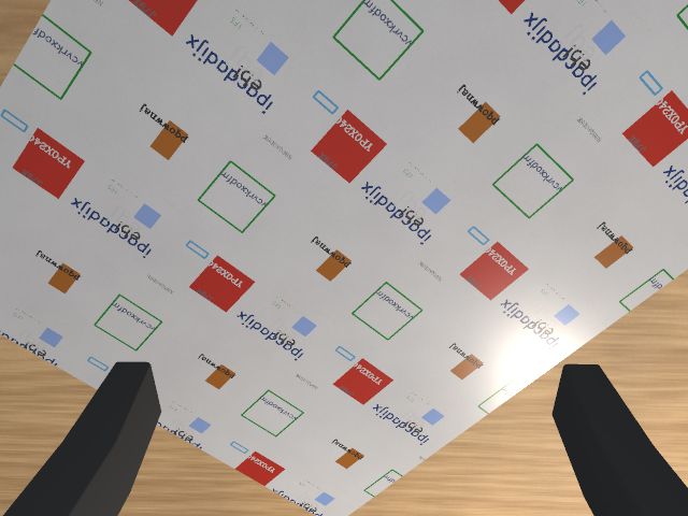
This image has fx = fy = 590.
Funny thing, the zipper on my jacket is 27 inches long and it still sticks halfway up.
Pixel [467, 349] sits 9 inches from the camera.
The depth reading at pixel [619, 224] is 8 inches.
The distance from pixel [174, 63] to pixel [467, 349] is 6 inches.
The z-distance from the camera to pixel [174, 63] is 7 inches.
